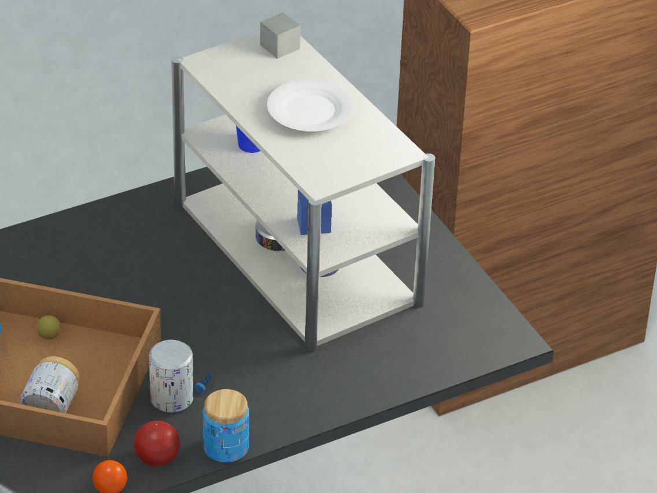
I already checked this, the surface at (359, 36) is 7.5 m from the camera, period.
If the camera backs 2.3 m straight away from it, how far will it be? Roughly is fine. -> 9.8 m
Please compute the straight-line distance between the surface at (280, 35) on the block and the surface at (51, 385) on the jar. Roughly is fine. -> 0.9 m
